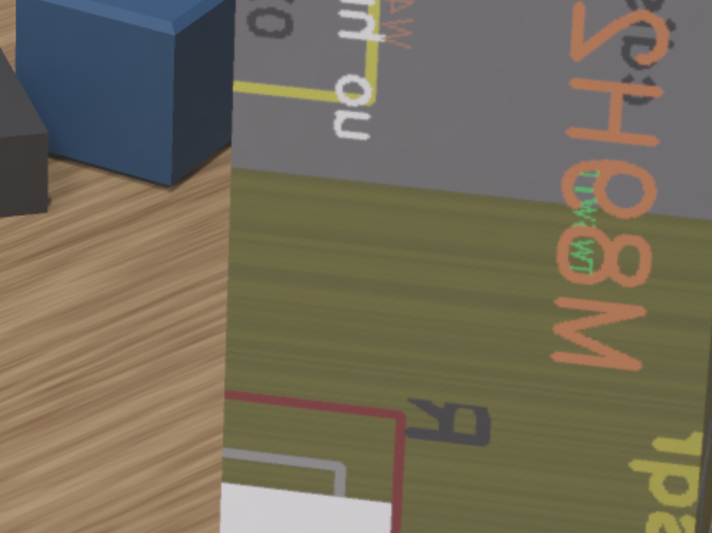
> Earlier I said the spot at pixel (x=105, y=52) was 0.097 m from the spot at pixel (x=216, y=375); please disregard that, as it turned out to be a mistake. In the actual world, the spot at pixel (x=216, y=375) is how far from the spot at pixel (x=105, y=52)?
About 0.071 m.
